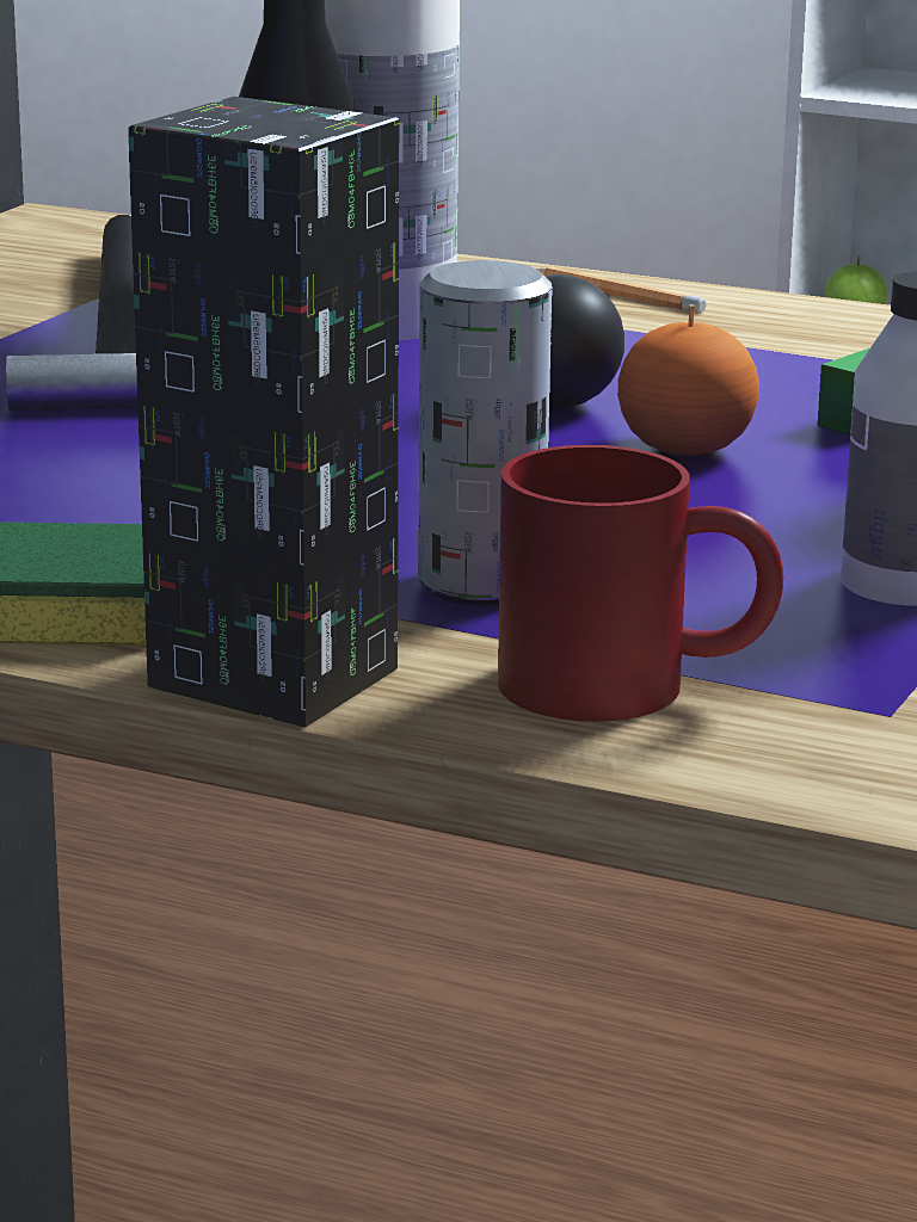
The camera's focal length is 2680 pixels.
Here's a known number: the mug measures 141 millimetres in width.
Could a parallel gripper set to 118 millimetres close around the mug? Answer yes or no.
No

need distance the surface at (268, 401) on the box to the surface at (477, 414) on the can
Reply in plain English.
Straight line: 189 millimetres.

